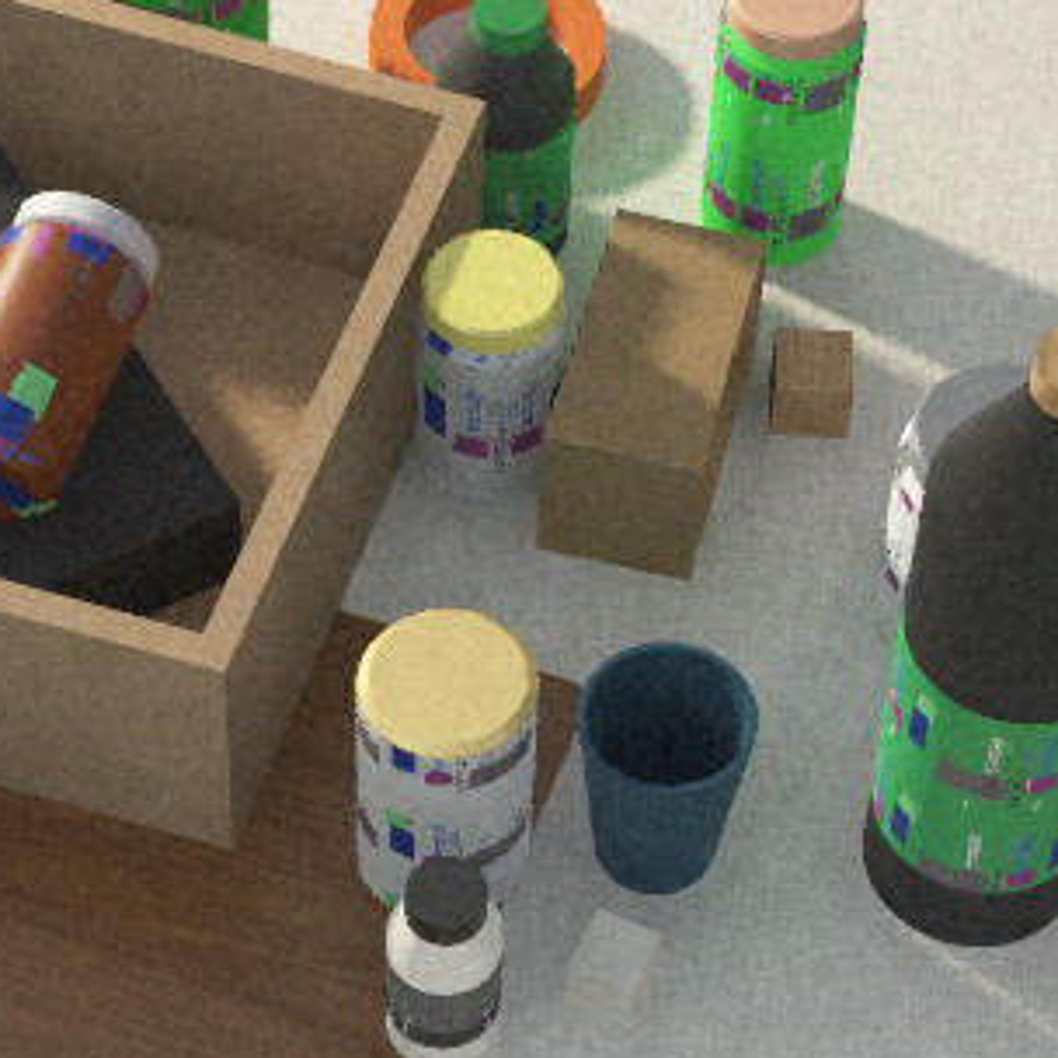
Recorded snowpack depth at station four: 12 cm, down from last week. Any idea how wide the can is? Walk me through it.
Depth ~ 147.6 cm
Endpoints: (360, 758), (534, 758)
Apparent size = 534 - 360 = 174 px
Focal length ~ 4030 px
Physical size = depth * apparent size / focal length = 147.6 * 174 / 4030 = 6.4 cm
